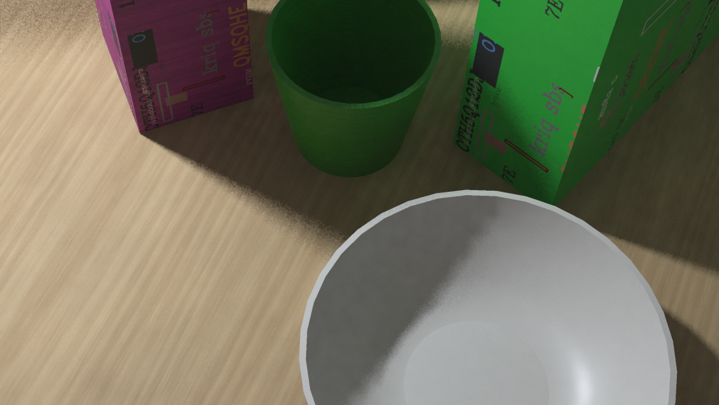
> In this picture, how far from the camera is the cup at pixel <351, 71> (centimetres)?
approx. 63 cm
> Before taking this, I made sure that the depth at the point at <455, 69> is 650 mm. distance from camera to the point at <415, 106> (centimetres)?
approx. 56.7 cm
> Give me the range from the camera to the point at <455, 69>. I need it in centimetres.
65 cm
